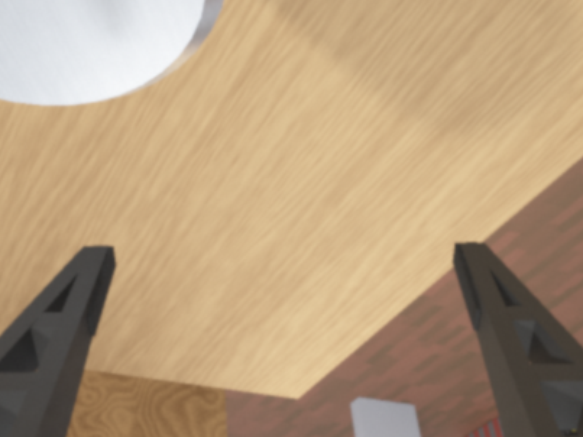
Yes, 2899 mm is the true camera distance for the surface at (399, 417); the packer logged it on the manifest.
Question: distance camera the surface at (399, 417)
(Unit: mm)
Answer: 2899 mm

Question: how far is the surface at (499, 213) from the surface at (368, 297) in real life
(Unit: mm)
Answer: 101 mm

